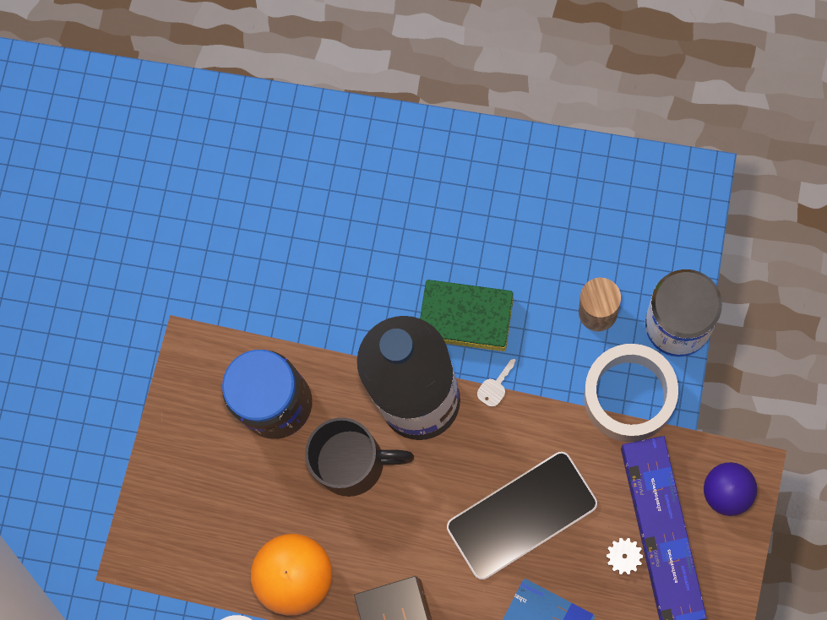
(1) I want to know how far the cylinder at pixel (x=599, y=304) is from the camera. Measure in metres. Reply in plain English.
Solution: About 1.72 m.
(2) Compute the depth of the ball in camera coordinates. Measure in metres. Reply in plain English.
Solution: Its depth is about 1.69 m.
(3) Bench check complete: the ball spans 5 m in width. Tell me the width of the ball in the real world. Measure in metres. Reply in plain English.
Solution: 5 m can't be right. It looks like about 0.05 m.
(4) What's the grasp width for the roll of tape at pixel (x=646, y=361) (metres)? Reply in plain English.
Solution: Roughly 0.1 m.
